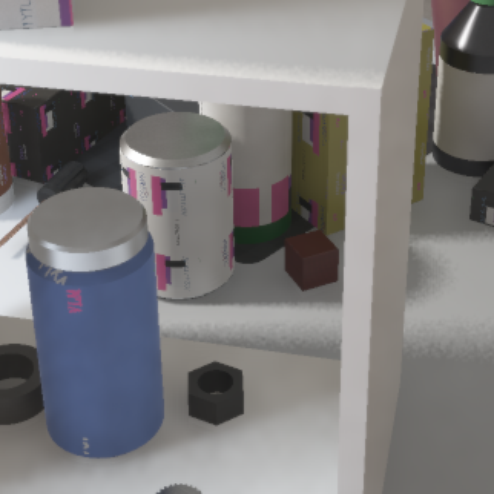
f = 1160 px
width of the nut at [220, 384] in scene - 3.2cm
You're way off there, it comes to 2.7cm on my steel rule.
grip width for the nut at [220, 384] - 2.7cm
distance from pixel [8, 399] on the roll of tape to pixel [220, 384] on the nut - 10.5cm
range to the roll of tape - 56.3cm
